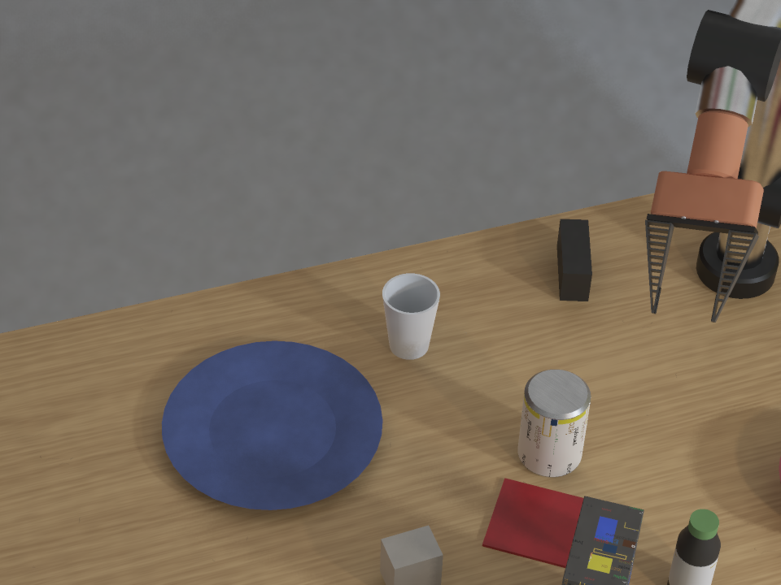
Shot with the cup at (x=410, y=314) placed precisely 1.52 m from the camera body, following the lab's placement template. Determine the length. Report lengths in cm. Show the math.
Depth = 152.0 cm (from the question)
Opposite edges: (397, 356), (415, 274)
Size in the image = sqrt((415 - 397)**2 + (356 - 274)**2) = 84 px
Focal length ~ 1730 px
Physical size = depth * size in the image / focal length = 152.0 * 84 / 1730 = 7.4 cm
